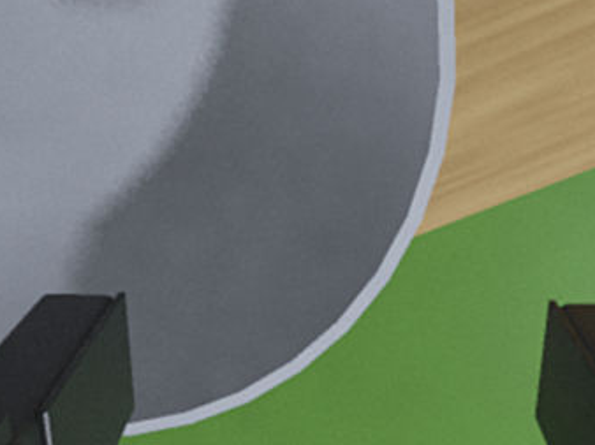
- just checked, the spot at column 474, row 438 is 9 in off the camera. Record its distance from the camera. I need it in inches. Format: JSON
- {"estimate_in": 9}
